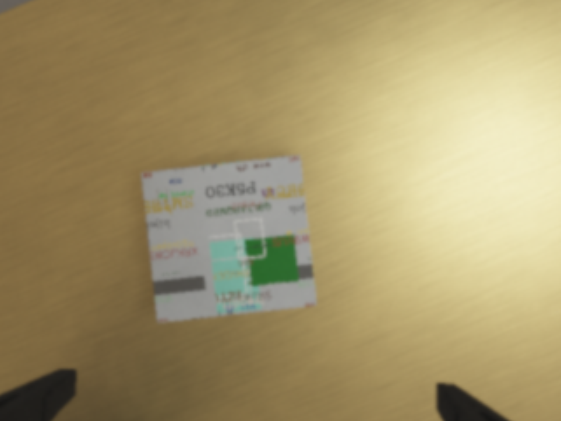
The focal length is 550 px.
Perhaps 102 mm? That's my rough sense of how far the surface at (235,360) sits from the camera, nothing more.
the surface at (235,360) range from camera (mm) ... 438
